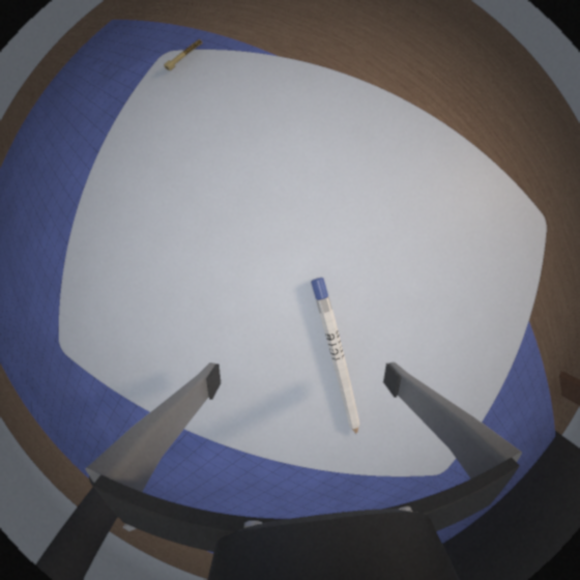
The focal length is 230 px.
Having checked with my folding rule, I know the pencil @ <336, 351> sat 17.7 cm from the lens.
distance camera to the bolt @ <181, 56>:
14.3 cm
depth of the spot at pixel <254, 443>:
19.8 cm
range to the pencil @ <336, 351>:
17.7 cm
